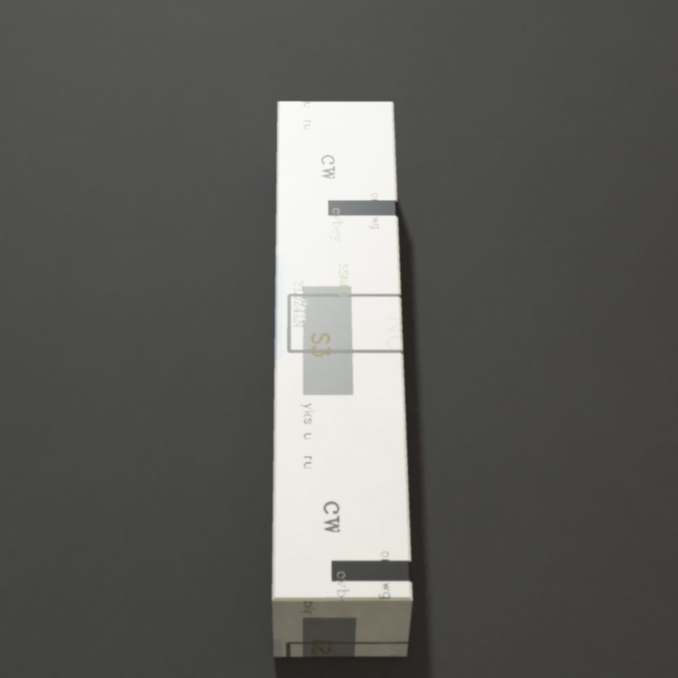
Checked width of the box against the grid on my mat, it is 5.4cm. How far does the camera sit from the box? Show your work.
Actual span = 5.4 cm (from the question)
Edges: (274, 379), (403, 379)
Span in the image = 403 - 274 = 129 px
Focal length ~ 1840 px
Distance from the camera = focal length * actual span / span in the image = 1840 * 5.4 / 129 = 77.0 cm
